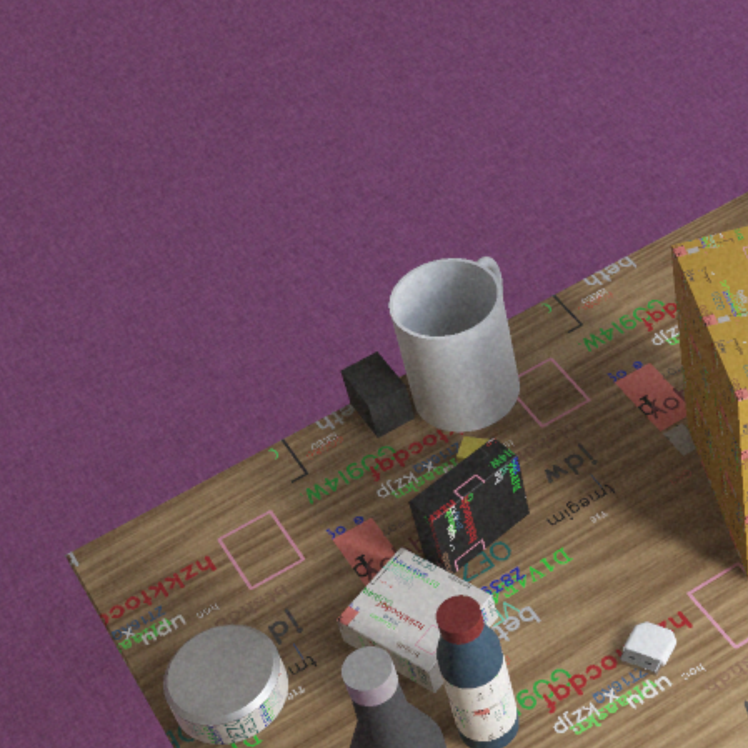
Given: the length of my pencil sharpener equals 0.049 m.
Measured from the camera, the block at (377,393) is 1.4 m away.
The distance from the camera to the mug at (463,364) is 1.4 m.
